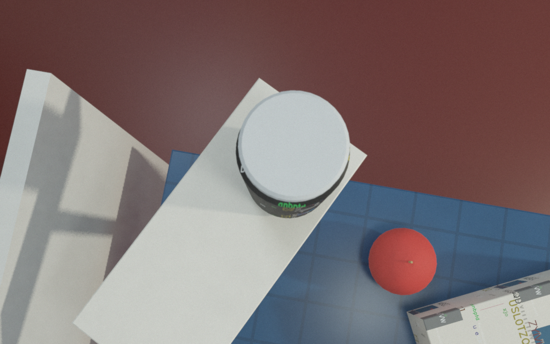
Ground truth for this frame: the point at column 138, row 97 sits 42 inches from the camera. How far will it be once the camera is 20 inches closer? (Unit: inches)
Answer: 22 inches
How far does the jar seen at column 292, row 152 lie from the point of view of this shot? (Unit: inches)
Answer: 8.9 inches
